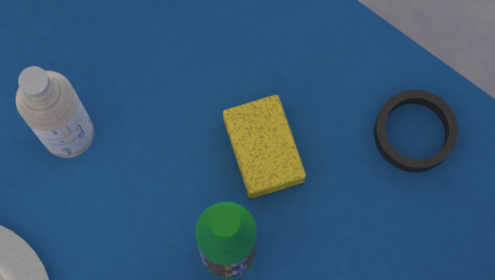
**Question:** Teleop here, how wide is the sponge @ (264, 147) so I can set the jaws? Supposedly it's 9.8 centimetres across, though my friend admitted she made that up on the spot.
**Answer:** Around 7.1 centimetres

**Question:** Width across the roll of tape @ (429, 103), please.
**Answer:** Around 9.7 centimetres

